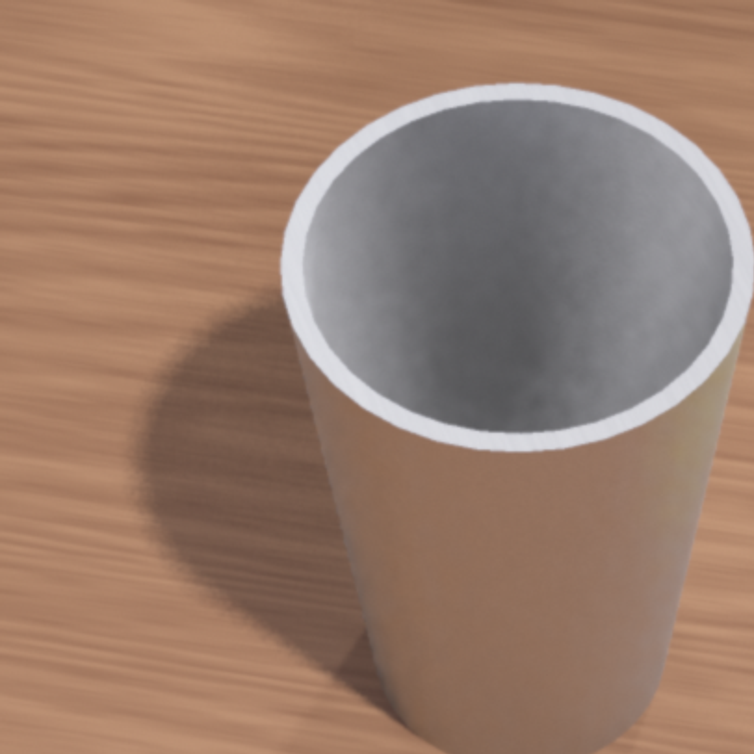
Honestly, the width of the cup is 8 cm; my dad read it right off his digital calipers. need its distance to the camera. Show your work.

Actual span ≈ 8.0 cm (your figure)
Opposite edges: (303, 374), (710, 470)
Span in the image = √((710 − 303)² + (470 − 374)²) = 418 px
Focal length ≈ 4060 px
Depth = focal length × actual span ÷ span in the image = 4060 × 8.0 ÷ 418 = 77.7 cm
